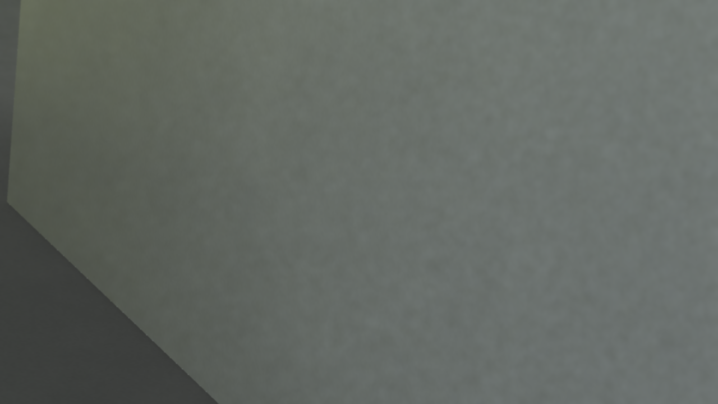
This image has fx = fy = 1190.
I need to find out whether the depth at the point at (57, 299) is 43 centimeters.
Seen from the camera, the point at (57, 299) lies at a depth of 27 centimeters.
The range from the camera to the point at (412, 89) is 18 centimeters.
